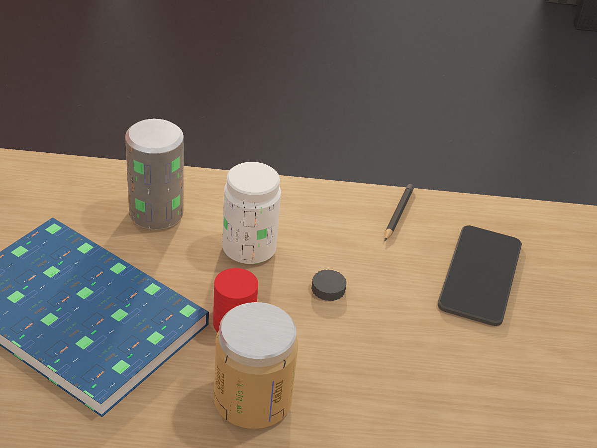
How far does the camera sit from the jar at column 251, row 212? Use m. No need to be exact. 1.08 metres from the camera.
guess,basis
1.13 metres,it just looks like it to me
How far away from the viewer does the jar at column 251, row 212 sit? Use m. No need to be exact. Its depth is about 1.08 metres.
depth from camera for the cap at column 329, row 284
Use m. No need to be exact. The cap at column 329, row 284 sits about 1.11 metres away.
